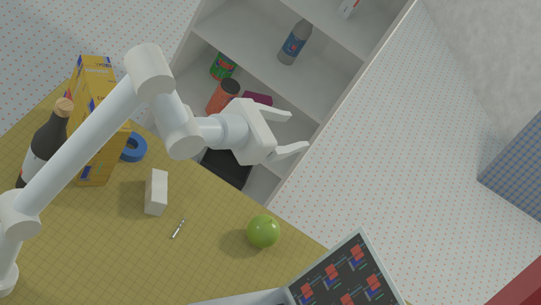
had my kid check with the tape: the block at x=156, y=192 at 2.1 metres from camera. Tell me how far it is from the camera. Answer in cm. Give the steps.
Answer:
Distance ≈ 210.0 cm (given)
Answer: 210.0 cm
